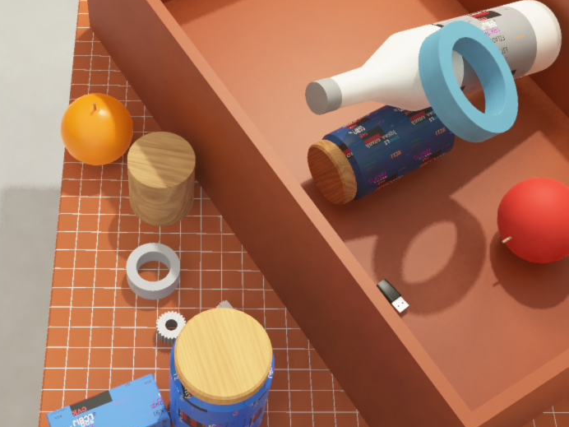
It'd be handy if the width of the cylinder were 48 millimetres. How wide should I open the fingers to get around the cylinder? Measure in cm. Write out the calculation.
Distance ≈ 92.0 cm
Edge pixels: (128, 178), (194, 178)
Size in the image = 194 - 128 = 66 px
Focal length ≈ 990 px
Real size = distance × size in the image / focal length = 92.0 × 66 / 990 = 6.1 cm
